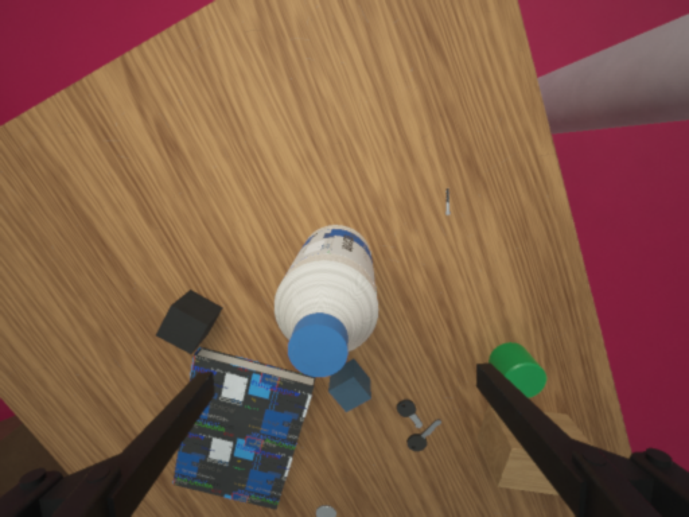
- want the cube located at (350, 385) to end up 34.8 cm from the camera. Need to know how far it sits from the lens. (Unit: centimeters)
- About 31.3 cm.
